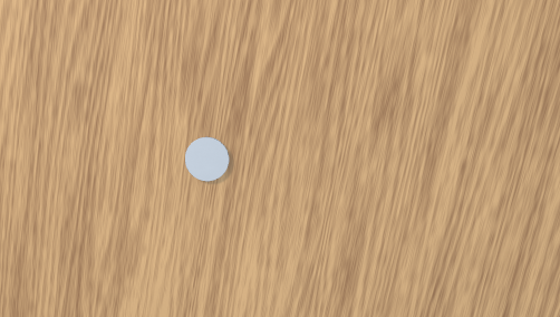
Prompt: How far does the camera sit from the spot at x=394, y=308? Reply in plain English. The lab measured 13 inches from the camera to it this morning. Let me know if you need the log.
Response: The camera is 13 inches from the spot at x=394, y=308.

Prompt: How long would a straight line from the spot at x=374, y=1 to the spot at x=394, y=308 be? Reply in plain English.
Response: I get 7.9 inches.

